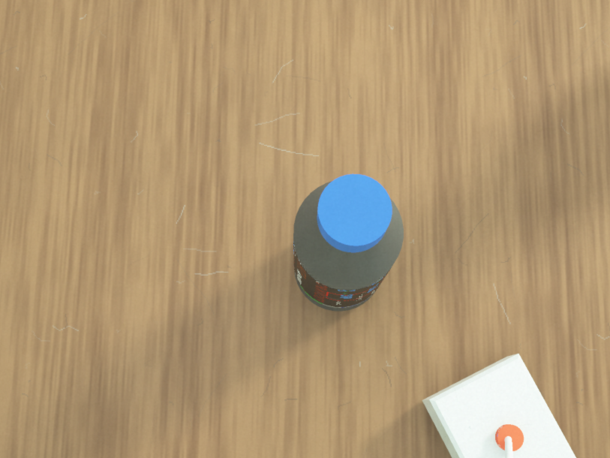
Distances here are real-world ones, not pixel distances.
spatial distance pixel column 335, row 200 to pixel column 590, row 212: 0.2 metres
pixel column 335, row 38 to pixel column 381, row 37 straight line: 0.03 metres
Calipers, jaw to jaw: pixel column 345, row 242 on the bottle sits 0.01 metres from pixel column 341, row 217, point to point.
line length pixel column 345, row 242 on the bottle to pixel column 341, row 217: 0.01 metres
